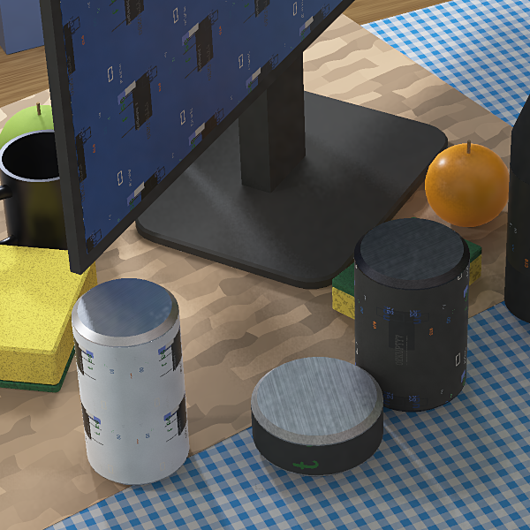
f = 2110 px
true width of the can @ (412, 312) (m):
0.07
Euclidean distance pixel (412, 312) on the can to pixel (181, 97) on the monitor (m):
0.21
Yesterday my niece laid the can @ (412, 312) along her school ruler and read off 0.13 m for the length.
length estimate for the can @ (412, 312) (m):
0.13
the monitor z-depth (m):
1.43
